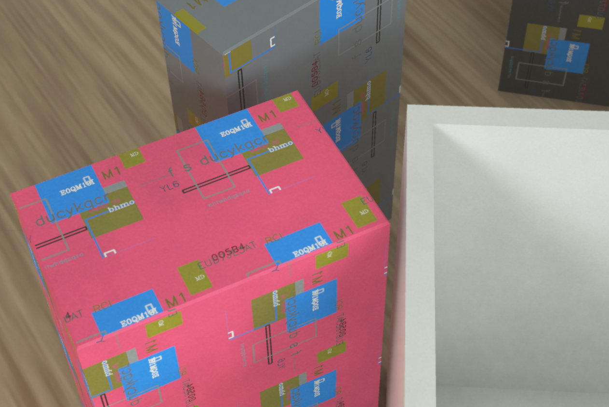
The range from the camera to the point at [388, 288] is 20.9 in.
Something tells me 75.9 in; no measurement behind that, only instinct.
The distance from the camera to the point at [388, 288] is 20.9 in.
